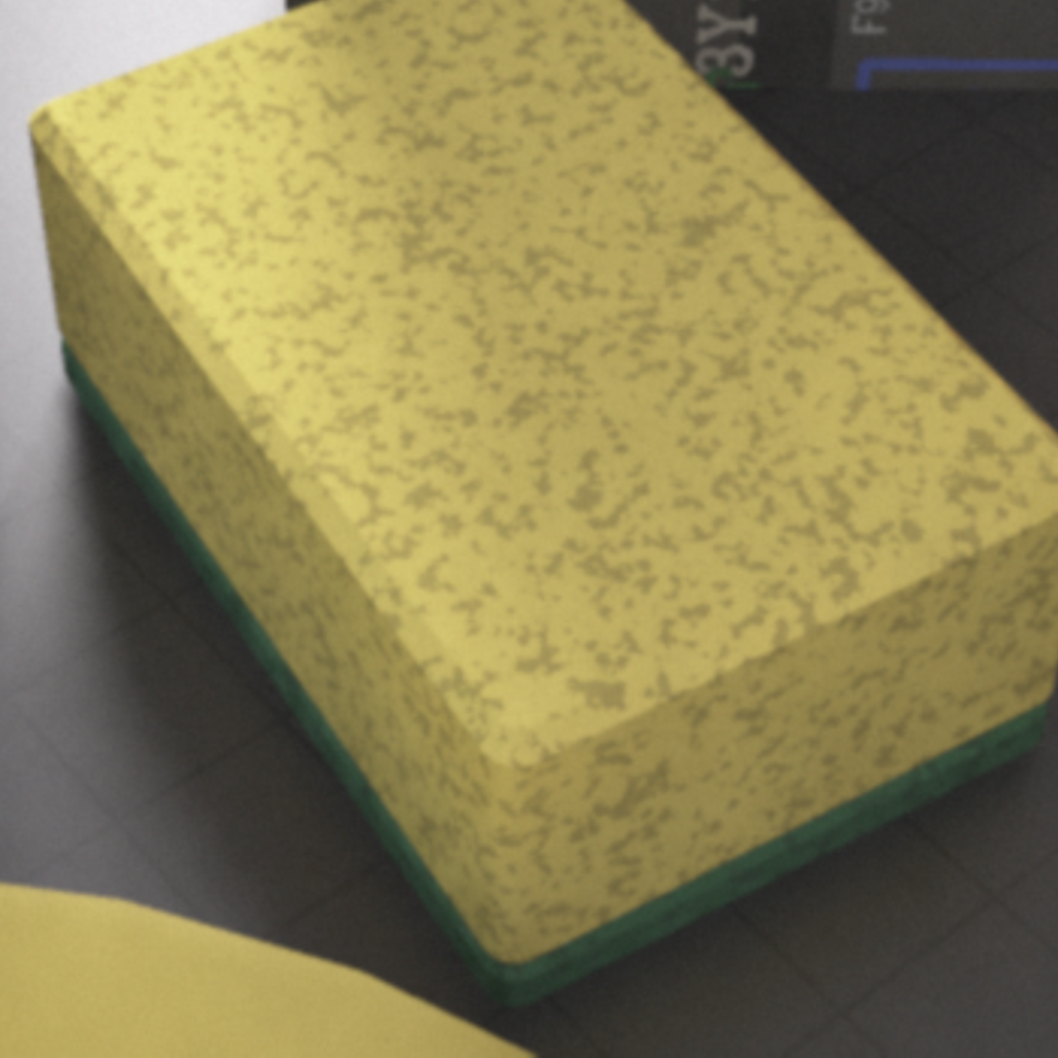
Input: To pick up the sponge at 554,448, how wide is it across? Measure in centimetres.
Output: around 7.1 cm
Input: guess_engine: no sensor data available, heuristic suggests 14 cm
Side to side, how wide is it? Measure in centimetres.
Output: around 7.1 cm
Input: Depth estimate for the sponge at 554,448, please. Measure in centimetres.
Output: around 26.7 cm
